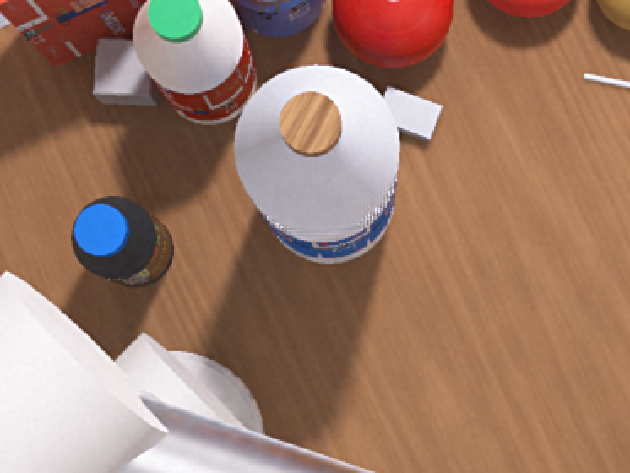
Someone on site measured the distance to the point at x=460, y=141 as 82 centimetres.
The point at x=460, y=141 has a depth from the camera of 82 centimetres.
